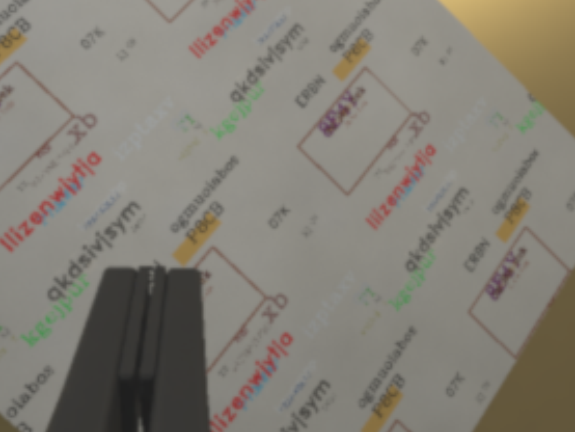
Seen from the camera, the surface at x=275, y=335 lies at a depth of 20 centimetres.
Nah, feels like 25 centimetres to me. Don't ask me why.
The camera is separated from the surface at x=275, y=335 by 20 centimetres.
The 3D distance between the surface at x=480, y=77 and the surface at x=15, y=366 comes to 20 centimetres.
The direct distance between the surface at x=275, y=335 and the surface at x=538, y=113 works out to 14 centimetres.
